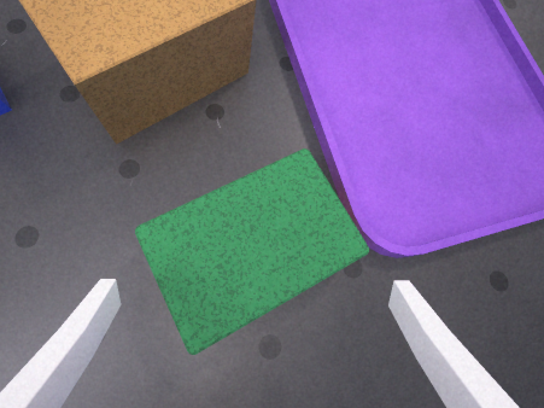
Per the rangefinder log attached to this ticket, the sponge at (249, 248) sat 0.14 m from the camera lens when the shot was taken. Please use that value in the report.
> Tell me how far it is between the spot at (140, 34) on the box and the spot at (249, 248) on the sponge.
Roughly 0.102 m
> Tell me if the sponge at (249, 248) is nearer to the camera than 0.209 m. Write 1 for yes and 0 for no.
1
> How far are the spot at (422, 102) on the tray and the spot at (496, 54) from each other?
Roughly 0.073 m
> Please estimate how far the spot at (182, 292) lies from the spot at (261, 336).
Roughly 0.05 m
